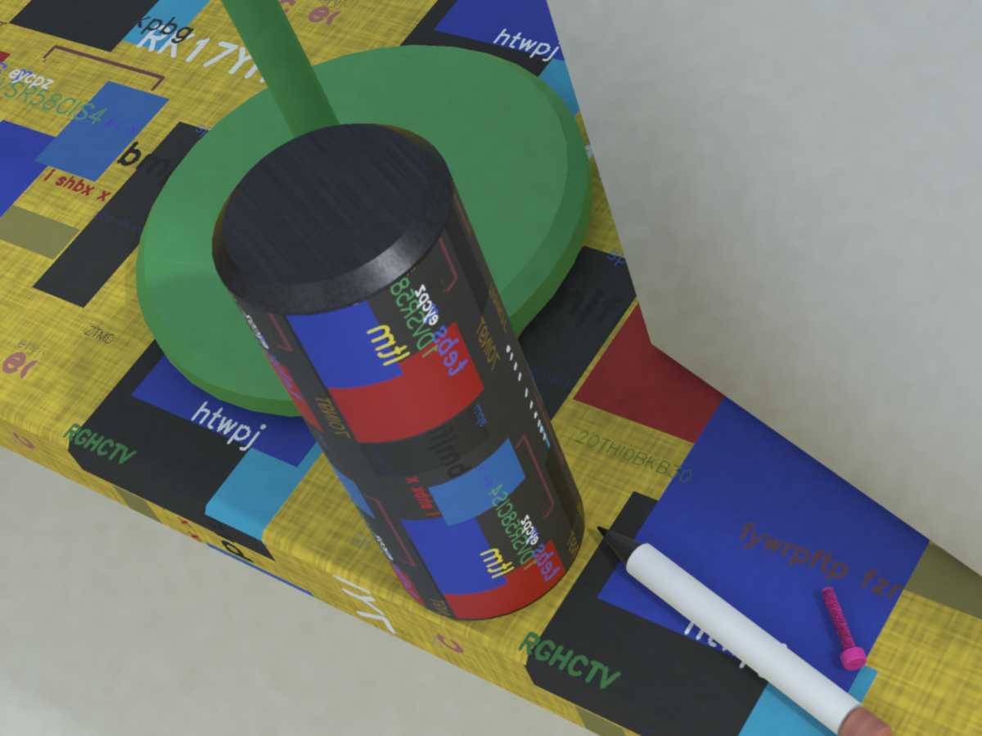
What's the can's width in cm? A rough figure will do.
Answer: 5 centimeters
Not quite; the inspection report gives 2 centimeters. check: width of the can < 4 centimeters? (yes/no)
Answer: yes
